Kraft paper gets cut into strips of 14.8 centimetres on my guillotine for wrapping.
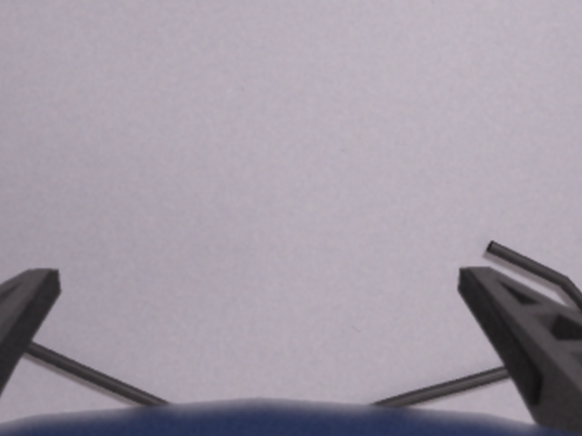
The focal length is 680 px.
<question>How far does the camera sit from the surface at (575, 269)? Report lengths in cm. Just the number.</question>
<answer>22.8</answer>
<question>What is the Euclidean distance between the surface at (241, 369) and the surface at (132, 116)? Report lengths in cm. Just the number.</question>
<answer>9.1</answer>
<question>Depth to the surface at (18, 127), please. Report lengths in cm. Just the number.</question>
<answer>22.1</answer>
